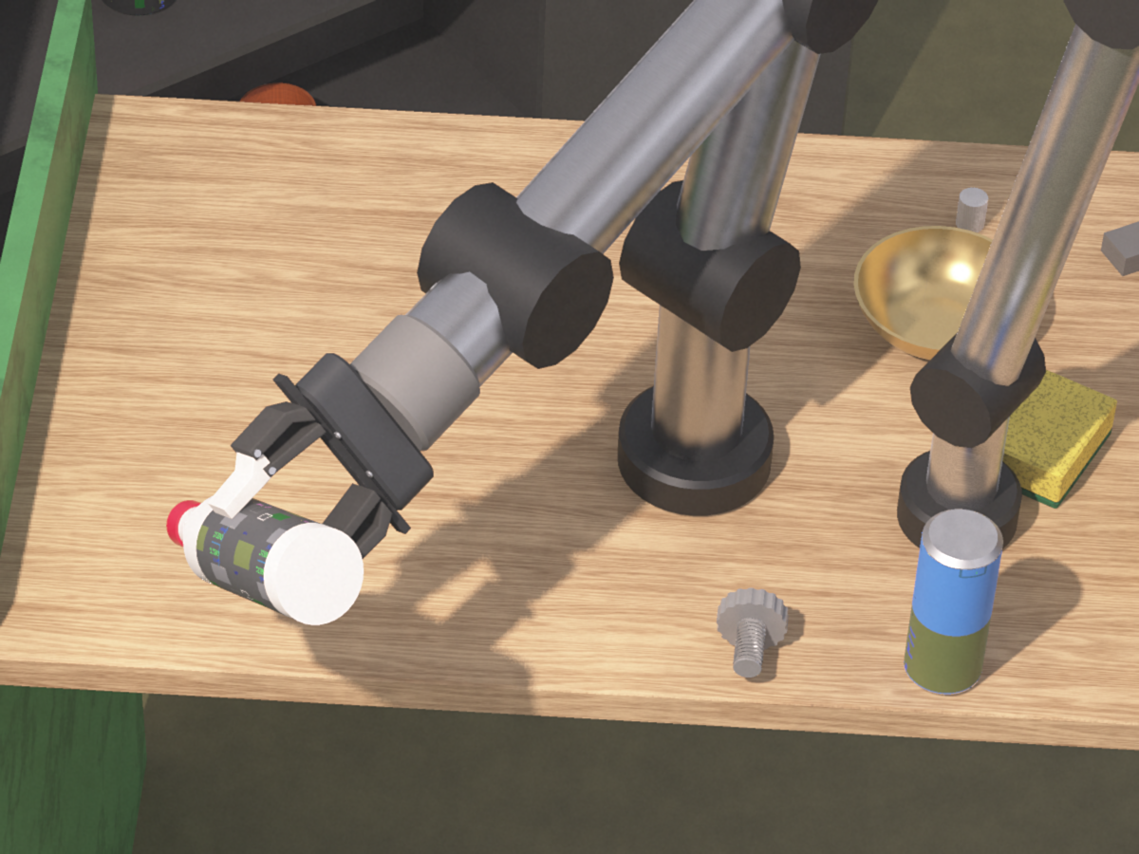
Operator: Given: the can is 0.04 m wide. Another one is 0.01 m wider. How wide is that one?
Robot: 0.05 m
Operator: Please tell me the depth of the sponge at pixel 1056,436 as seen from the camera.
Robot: about 2.07 m
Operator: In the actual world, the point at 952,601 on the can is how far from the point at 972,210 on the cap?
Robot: about 0.36 m
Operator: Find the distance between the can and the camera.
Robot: about 1.92 m
